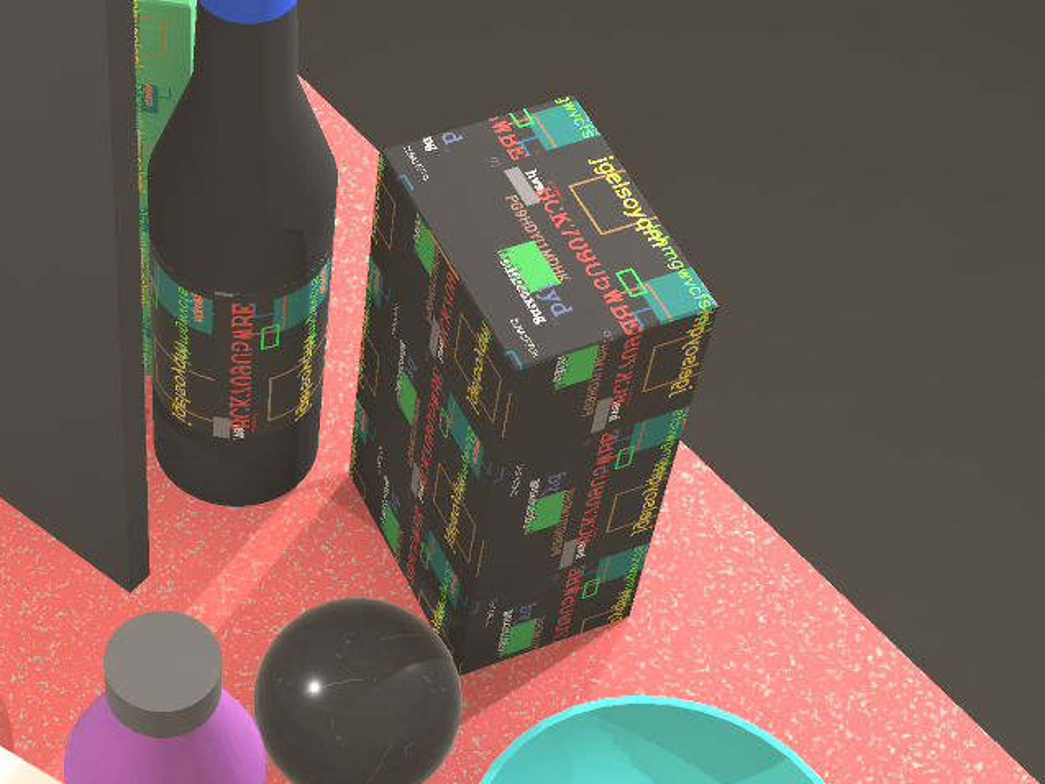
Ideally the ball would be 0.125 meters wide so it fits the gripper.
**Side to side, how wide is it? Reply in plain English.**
Just about 0.065 meters.

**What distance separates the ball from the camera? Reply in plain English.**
0.694 meters.

